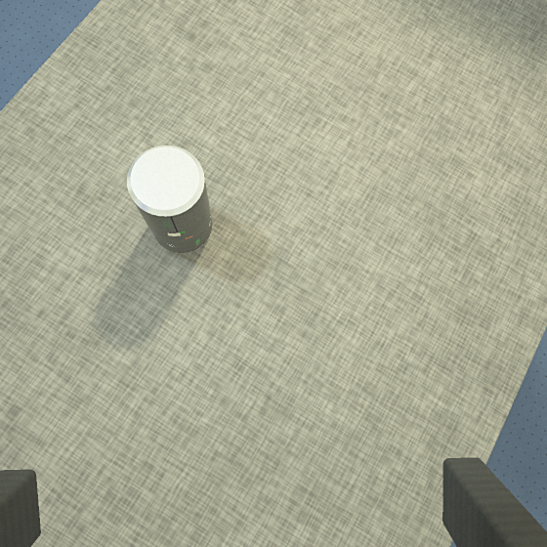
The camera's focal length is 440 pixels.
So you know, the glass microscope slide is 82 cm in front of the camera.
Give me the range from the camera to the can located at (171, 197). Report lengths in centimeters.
about 37.1 cm
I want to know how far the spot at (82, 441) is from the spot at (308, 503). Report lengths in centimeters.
about 23.2 cm
